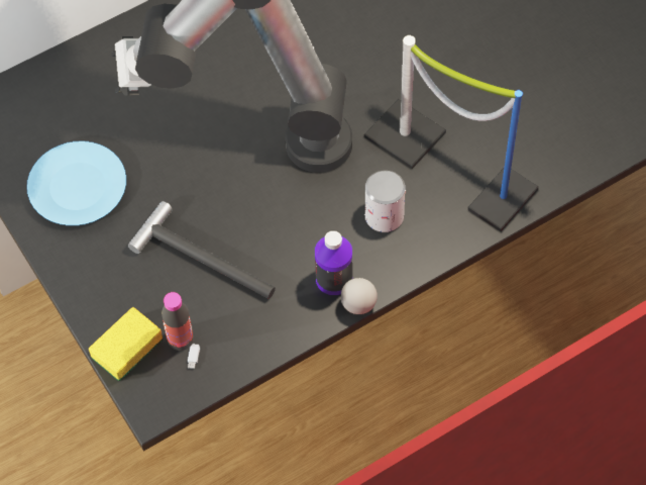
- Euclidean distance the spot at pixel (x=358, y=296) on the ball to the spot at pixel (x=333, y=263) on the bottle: 0.08 m.
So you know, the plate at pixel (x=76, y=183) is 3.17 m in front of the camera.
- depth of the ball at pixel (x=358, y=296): 2.97 m.
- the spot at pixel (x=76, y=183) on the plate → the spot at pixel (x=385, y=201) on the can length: 0.61 m.
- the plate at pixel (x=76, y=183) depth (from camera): 3.17 m.
